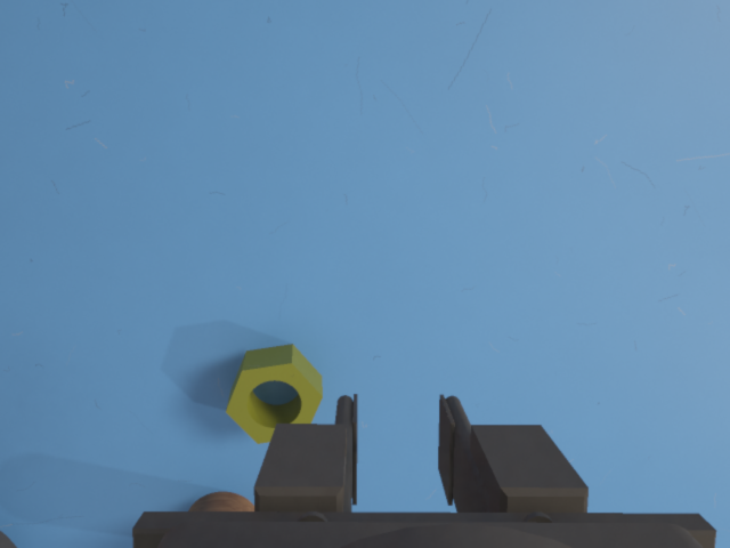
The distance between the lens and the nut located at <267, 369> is 10.8 inches.
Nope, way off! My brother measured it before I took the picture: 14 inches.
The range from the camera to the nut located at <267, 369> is 14 inches.
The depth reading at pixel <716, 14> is 13.3 inches.
